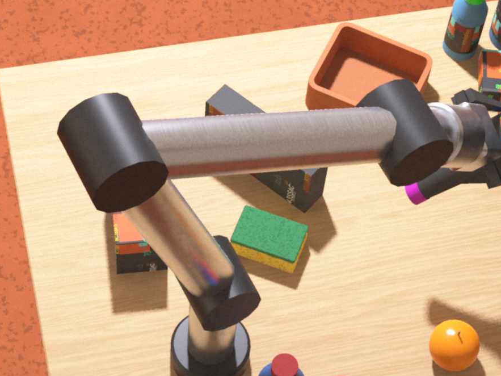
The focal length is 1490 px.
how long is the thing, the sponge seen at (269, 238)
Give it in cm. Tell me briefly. 9 cm end to end.
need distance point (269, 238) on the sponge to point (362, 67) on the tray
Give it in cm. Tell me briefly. Roughly 32 cm.
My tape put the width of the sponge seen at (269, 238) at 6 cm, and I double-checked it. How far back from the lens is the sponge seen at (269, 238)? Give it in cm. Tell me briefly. Depth: 180 cm.
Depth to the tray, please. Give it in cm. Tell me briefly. 199 cm.
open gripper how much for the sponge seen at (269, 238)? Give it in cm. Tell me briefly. Based on your figure, 6 cm.
